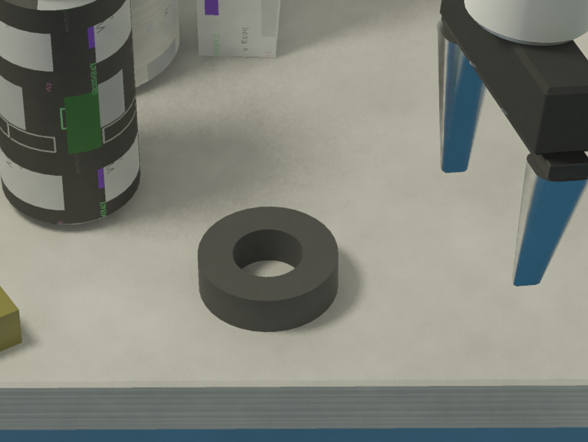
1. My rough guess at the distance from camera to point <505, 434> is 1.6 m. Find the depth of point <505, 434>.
2.448 m from the camera.
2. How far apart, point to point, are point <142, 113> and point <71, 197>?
roughly 0.094 m
